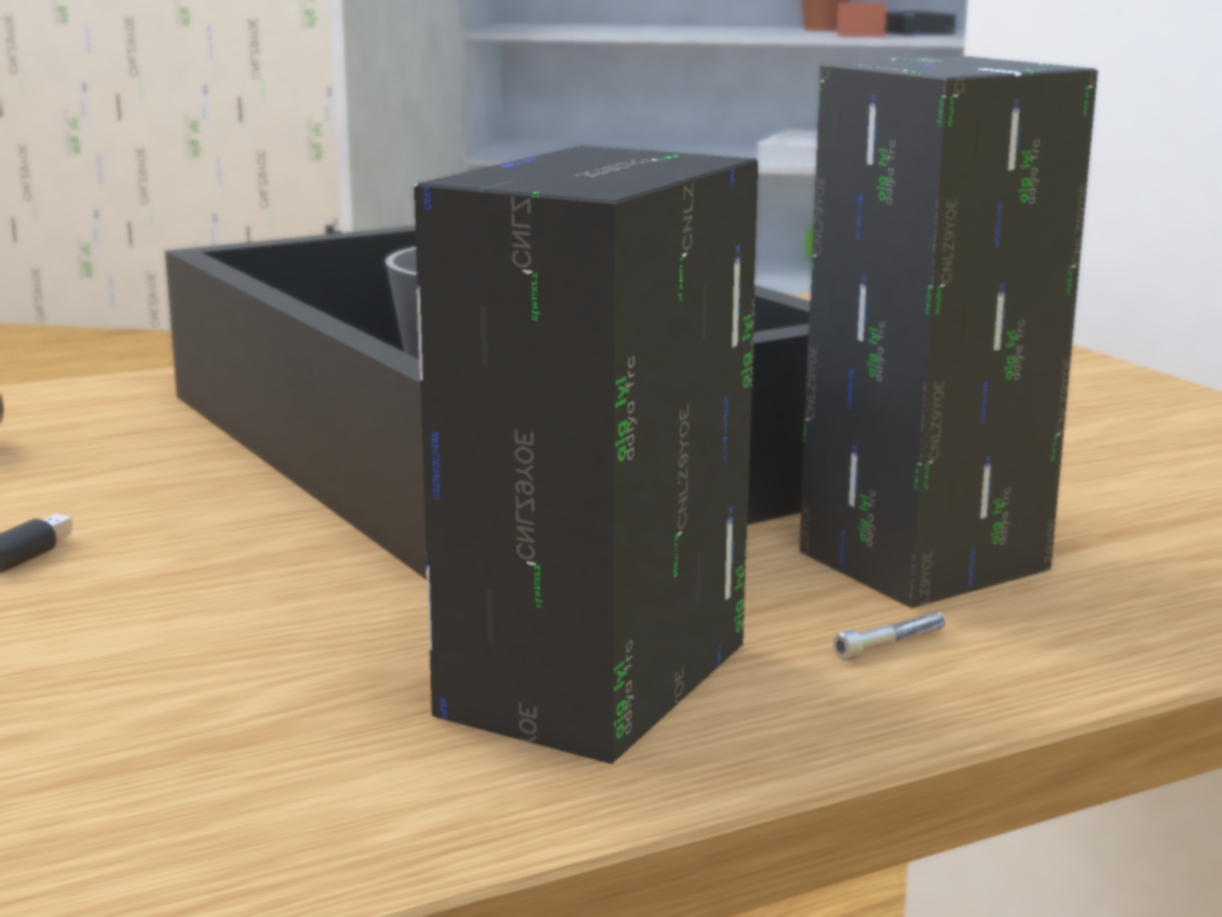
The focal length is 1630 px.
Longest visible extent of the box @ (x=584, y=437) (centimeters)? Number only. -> 18.3
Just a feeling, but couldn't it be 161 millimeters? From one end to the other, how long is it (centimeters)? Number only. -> 18.3
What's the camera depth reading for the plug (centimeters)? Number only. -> 60.8
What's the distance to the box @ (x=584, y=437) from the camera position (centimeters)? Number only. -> 43.9
